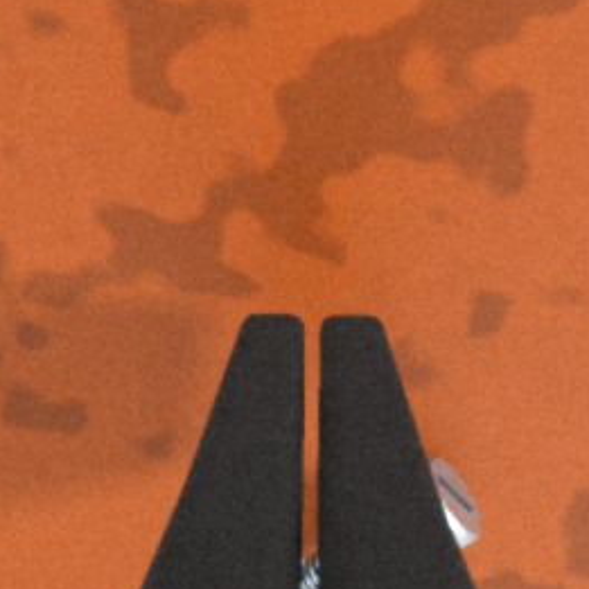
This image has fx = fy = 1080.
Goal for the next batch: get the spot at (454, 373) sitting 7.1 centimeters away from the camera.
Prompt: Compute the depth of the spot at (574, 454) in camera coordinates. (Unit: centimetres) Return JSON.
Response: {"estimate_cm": 9.4}

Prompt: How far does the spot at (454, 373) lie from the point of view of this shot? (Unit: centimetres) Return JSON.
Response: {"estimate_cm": 9}

